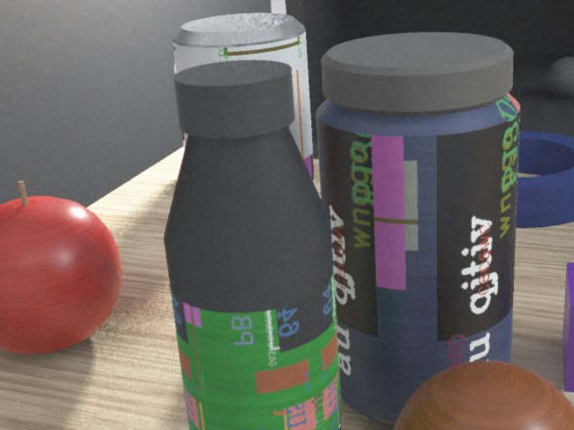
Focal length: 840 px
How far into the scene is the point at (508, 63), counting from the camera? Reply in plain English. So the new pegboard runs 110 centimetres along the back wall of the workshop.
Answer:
In camera coordinates, the point at (508, 63) has a depth of 26.1 centimetres.
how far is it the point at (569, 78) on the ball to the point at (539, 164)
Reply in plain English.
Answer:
The point at (569, 78) on the ball and the point at (539, 164) are 13.7 centimetres apart.
